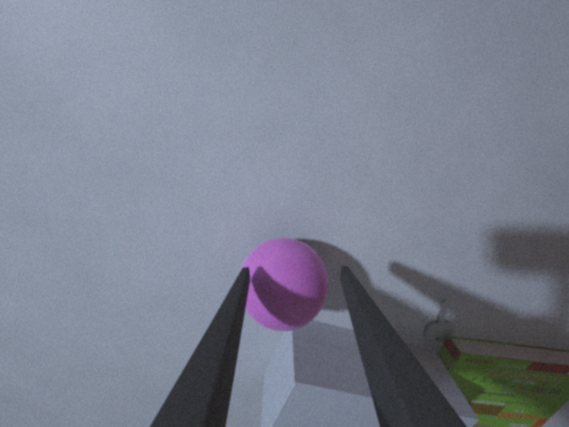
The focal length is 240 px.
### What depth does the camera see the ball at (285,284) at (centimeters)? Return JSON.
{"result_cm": 15}

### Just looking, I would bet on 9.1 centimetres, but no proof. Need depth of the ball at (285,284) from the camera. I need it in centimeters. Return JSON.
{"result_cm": 15}

